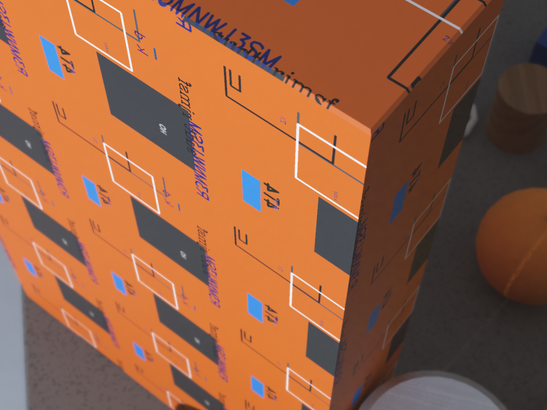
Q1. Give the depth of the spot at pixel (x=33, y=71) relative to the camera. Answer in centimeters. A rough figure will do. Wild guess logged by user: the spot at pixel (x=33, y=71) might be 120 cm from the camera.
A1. around 29 cm

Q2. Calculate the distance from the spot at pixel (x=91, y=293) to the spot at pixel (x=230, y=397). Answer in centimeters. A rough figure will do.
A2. around 8 cm

